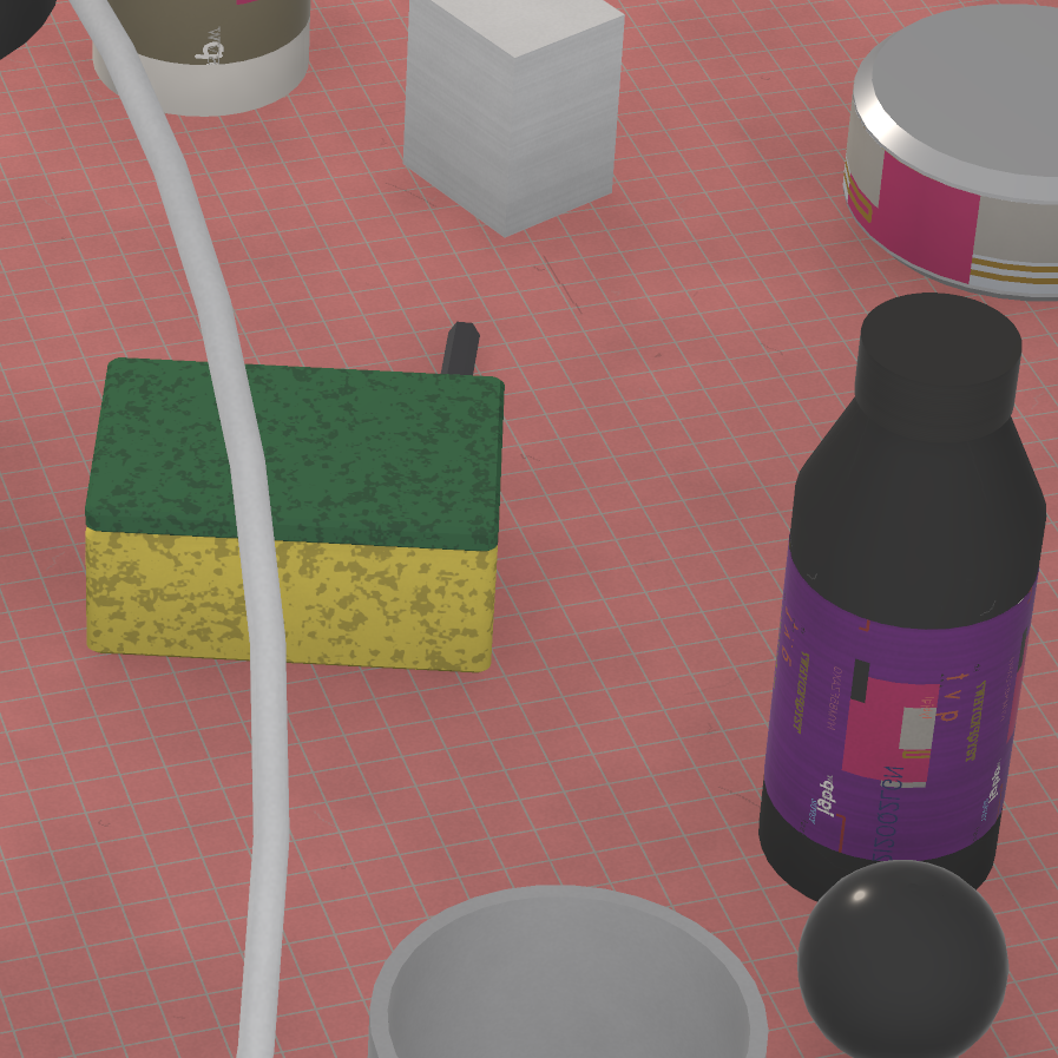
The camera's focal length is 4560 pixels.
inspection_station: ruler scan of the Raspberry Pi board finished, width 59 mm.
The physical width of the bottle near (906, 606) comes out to 47 mm.
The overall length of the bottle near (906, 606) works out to 116 mm.
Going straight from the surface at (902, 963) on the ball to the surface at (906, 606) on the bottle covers 67 mm.
